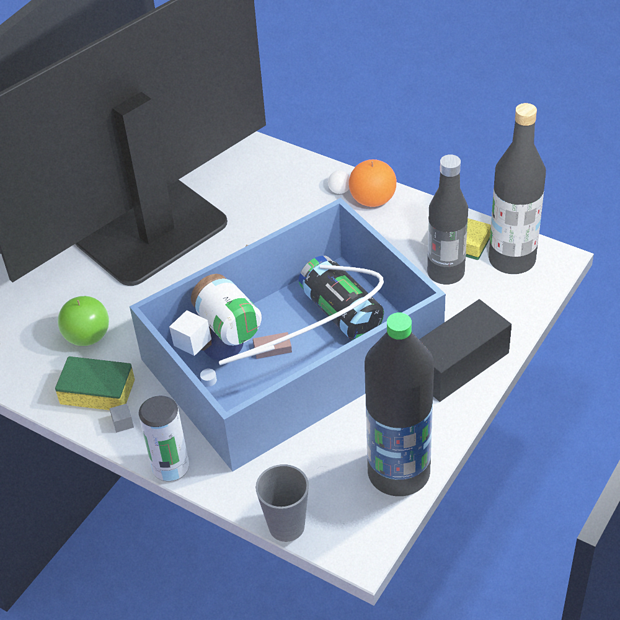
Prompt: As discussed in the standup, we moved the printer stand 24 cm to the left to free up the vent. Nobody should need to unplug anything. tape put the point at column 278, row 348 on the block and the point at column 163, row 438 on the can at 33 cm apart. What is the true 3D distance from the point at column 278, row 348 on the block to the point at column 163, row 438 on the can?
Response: That's given as 33 cm.

